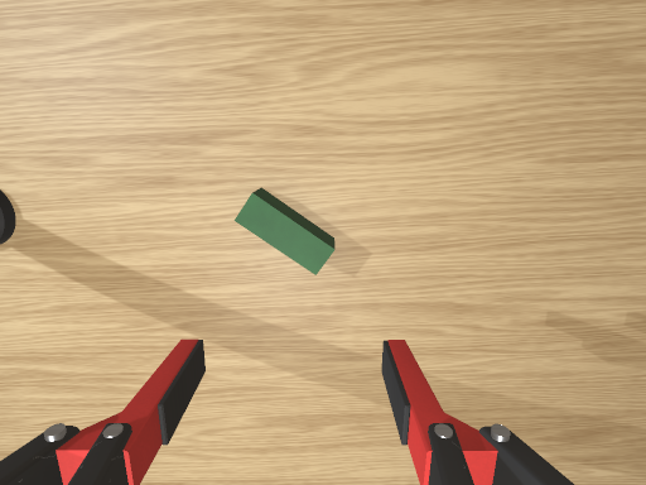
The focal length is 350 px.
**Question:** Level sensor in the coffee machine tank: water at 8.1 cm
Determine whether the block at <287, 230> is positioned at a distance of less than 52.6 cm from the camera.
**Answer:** yes

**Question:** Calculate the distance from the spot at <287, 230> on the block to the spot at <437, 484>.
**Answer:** Looks like 33.6 cm.

